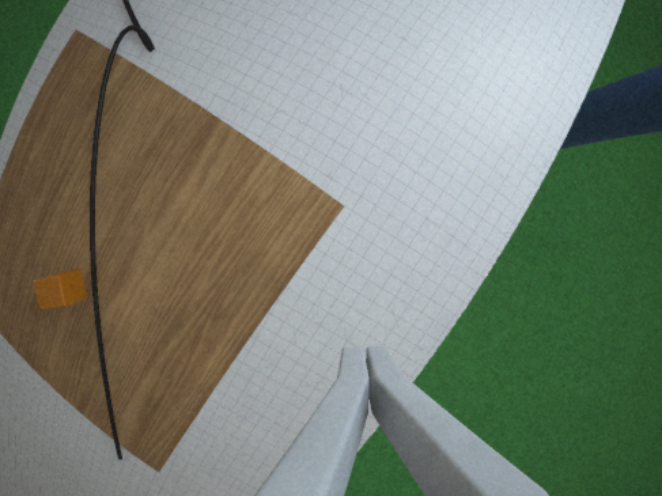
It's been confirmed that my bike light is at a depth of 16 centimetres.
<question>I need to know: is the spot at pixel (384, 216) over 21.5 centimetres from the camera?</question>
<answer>Yes</answer>
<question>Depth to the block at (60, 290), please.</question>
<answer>28.1 centimetres</answer>
